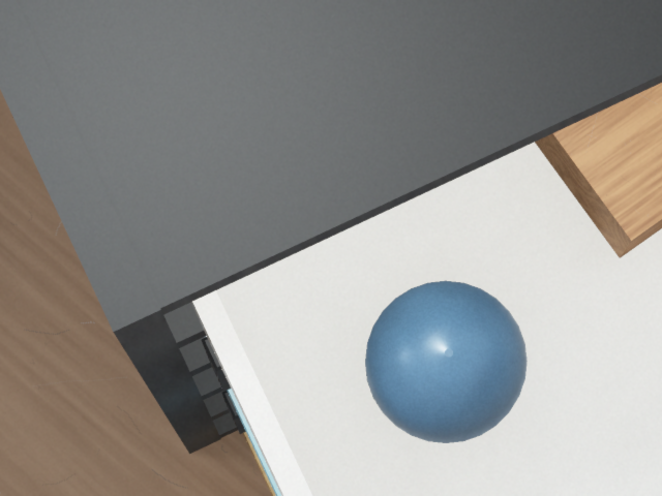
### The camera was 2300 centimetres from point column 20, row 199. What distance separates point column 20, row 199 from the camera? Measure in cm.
That 2300 centimetres doesn't fit this picture. I'd estimate 135.4 centimetres.

